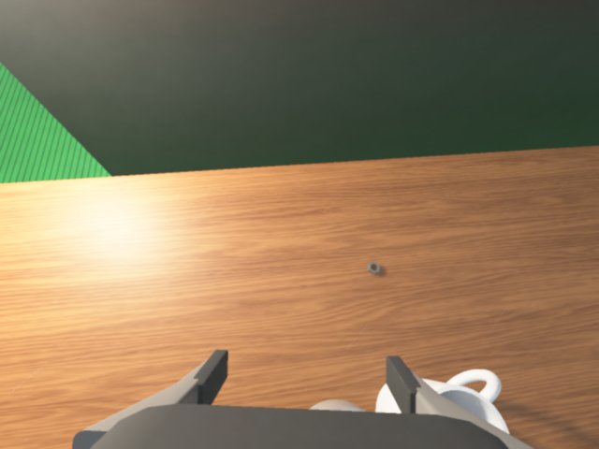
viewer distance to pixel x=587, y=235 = 40.8 centimeters
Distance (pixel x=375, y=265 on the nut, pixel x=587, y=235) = 30.7 centimeters
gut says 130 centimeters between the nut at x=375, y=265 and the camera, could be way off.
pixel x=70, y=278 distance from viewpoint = 34.8 centimeters
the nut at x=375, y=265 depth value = 37 centimeters
